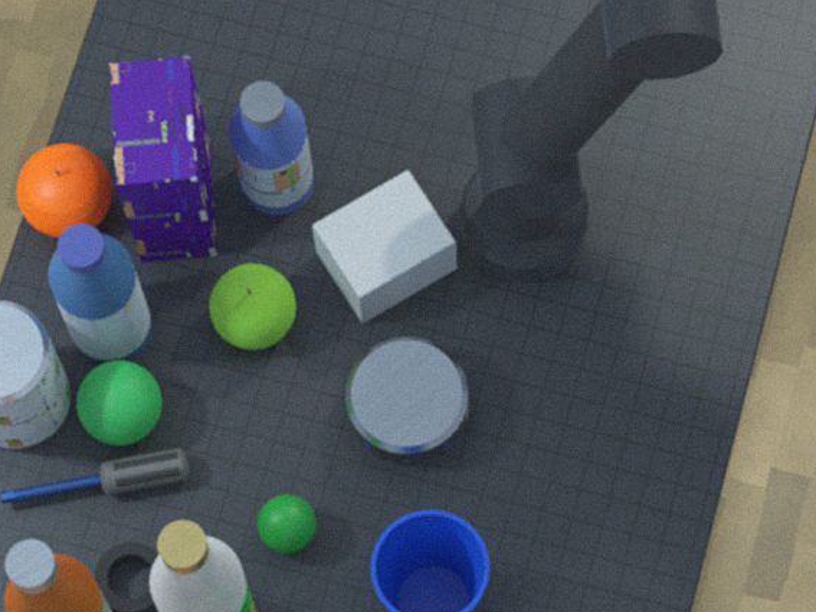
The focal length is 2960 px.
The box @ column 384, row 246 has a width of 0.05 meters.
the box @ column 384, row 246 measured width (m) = 0.05
